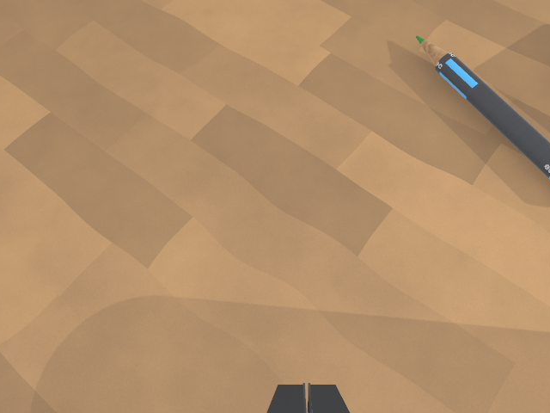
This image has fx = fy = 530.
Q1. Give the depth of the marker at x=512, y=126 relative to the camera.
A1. ~0.308 metres

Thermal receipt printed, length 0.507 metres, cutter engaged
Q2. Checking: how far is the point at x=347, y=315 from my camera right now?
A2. ~0.269 metres

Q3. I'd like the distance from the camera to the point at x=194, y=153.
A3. ~0.322 metres

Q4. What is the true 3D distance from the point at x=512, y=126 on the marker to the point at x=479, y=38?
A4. ~0.087 metres

